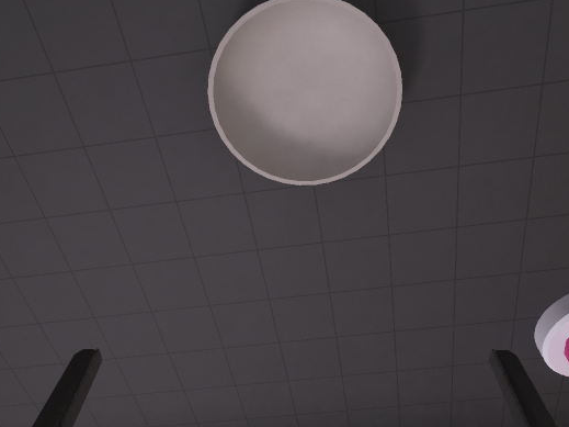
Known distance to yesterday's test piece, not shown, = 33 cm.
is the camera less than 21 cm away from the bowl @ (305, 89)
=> Nope
